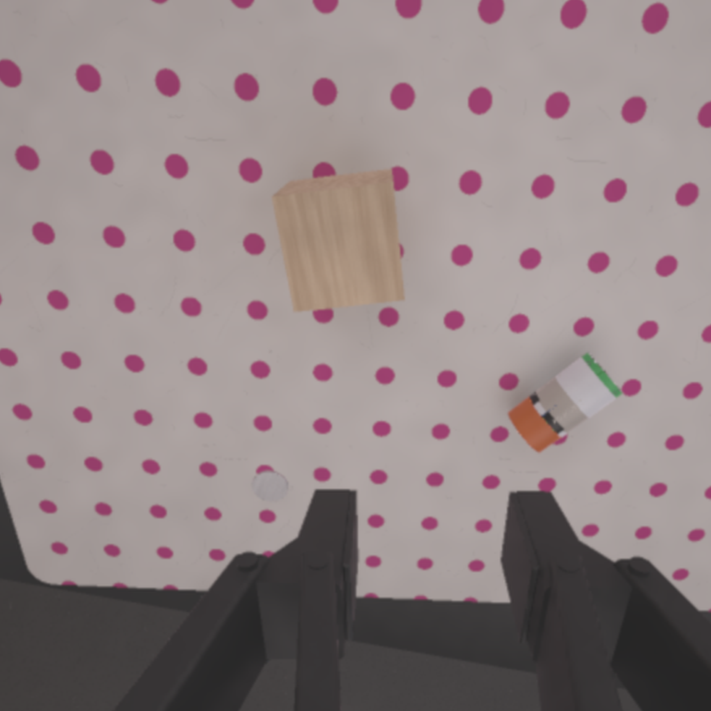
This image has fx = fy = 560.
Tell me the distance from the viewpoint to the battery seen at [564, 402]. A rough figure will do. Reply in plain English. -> The distance from the camera to the battery seen at [564, 402] is 26 centimetres.
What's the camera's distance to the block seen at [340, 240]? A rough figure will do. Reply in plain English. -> Measured from the camera, the block seen at [340, 240] is 22 centimetres away.
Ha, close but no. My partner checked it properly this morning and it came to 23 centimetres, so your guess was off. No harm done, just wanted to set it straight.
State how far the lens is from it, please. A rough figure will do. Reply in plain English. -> The block seen at [340, 240] sits 23 centimetres from the camera.
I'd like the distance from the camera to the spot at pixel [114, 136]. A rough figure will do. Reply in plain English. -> The distance from the camera to the spot at pixel [114, 136] is 26 centimetres.
